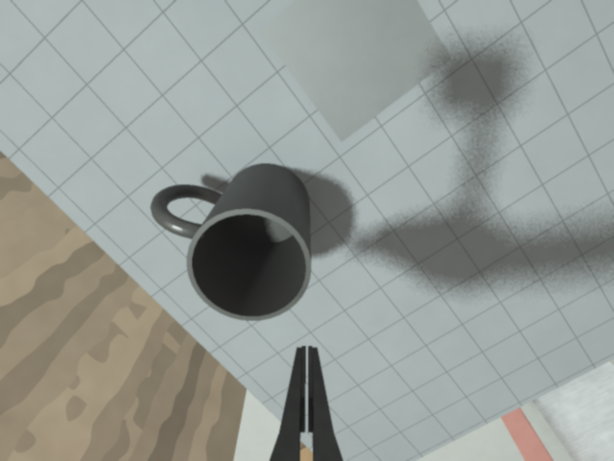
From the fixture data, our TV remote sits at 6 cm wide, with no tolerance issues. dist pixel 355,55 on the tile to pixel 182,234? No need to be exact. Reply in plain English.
The direct distance between pixel 355,55 on the tile and pixel 182,234 works out to 17 cm.
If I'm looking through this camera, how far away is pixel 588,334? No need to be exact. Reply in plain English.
The depth of pixel 588,334 is 38 cm.
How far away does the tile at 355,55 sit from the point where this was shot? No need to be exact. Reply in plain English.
Seen from the camera, the tile at 355,55 lies at a depth of 29 cm.
